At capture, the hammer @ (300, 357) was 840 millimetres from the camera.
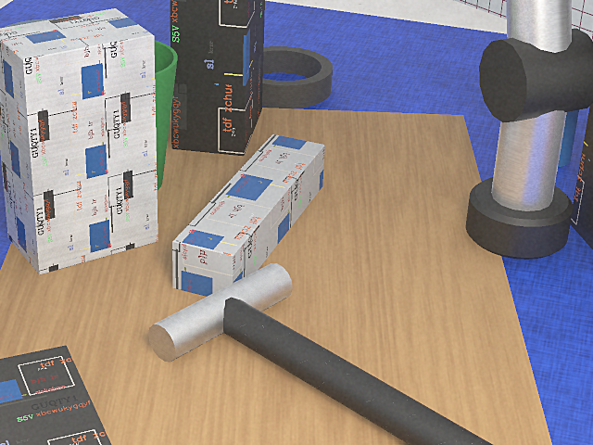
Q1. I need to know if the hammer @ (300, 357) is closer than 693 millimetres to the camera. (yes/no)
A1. no

